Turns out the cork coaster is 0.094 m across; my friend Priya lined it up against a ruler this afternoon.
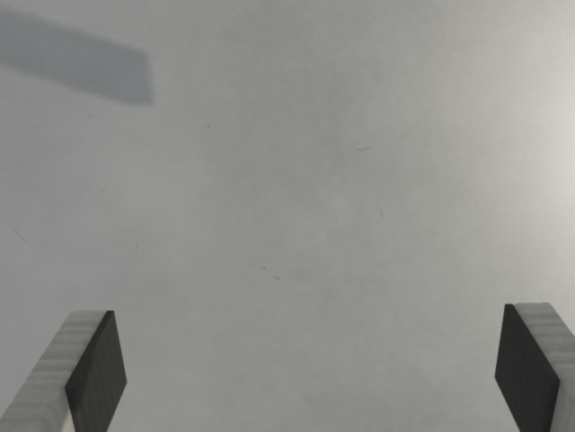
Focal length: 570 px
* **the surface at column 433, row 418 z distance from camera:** 0.23 m.
